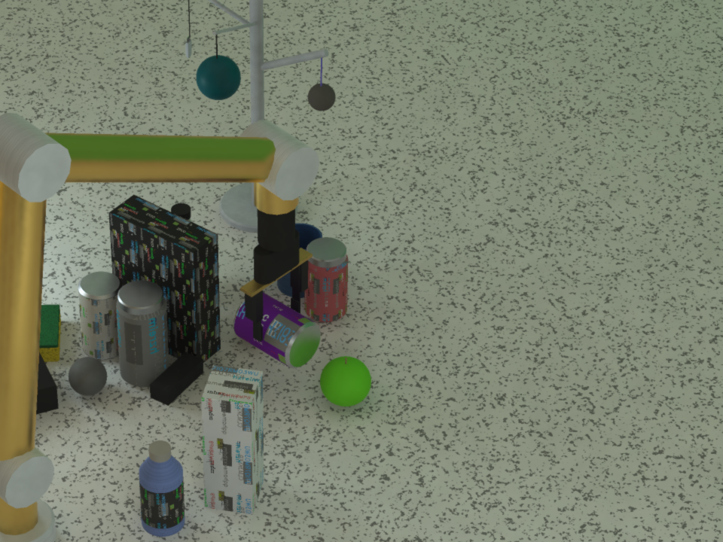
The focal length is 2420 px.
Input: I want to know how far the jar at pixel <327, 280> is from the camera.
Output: 3.62 metres
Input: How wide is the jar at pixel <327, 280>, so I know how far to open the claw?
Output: 0.06 metres
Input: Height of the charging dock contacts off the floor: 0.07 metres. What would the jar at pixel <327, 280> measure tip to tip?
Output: 0.13 metres
